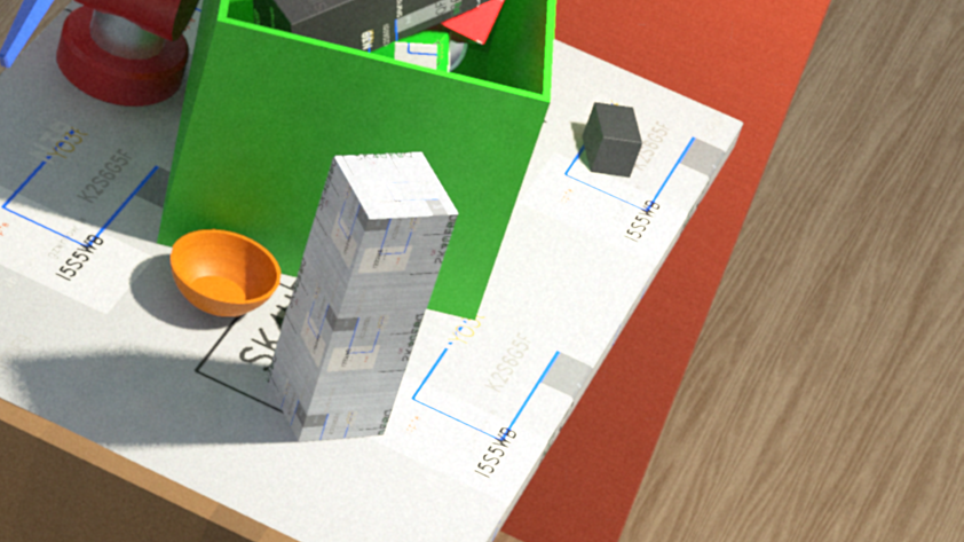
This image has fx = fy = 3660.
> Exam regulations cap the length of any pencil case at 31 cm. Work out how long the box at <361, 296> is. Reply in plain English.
Maybe 23 cm.
